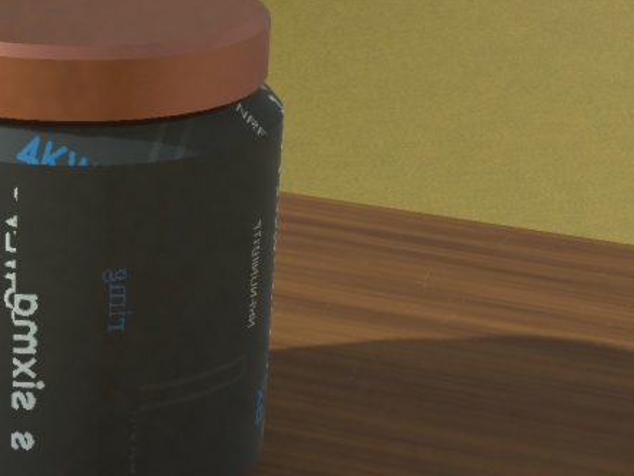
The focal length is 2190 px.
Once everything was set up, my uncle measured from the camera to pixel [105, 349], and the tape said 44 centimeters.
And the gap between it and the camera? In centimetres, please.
44 centimeters
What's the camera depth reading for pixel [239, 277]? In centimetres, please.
45.7 centimeters
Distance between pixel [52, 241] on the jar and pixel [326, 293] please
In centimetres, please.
19.1 centimeters
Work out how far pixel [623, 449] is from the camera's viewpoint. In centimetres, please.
52.5 centimeters
